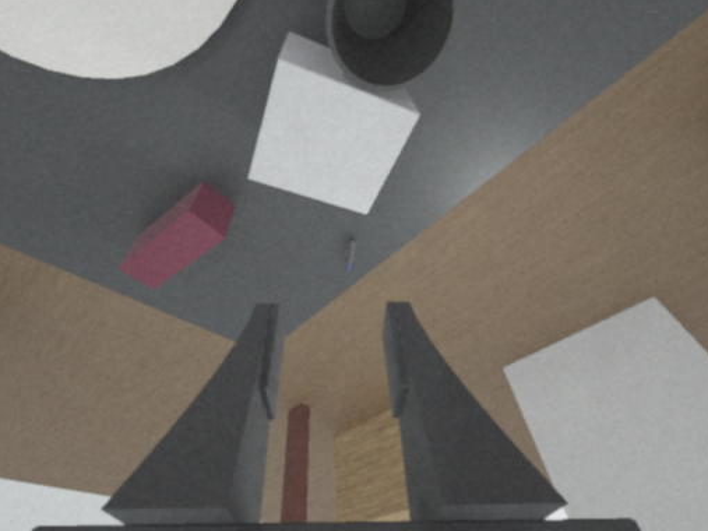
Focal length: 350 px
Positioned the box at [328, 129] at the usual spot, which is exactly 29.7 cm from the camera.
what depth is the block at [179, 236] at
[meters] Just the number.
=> 0.422
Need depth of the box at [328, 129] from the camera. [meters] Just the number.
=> 0.297
